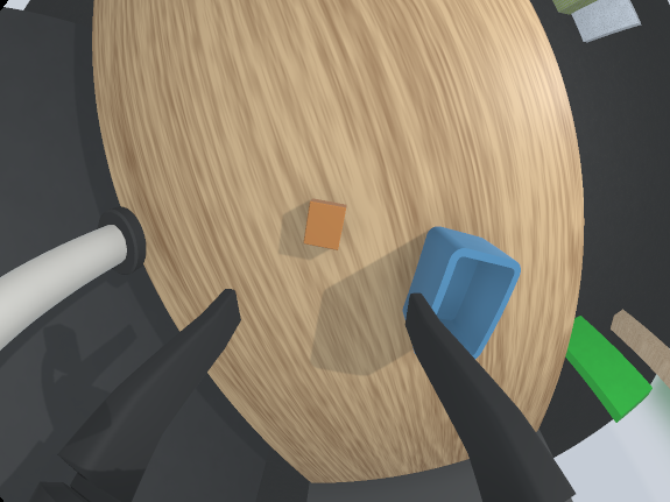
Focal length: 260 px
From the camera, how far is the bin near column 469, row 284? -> 254 millimetres
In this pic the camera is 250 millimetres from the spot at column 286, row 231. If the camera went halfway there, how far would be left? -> 125 millimetres
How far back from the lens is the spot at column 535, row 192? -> 216 millimetres
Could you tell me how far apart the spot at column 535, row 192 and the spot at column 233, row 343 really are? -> 401 millimetres
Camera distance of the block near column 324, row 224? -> 226 millimetres
